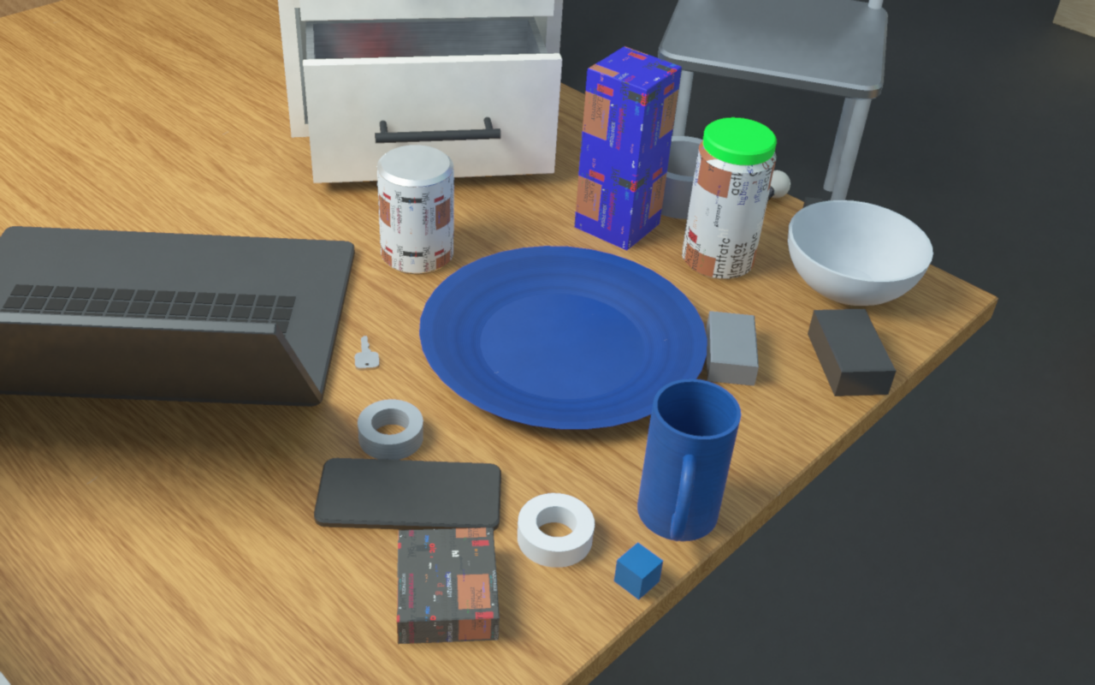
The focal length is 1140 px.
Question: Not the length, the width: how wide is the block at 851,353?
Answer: Roughly 59 mm

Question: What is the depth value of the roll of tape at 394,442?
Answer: Roughly 941 mm

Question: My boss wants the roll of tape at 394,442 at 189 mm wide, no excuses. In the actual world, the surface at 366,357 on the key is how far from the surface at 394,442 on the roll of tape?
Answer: Roughly 130 mm

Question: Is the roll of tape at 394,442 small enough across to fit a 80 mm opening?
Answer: Yes

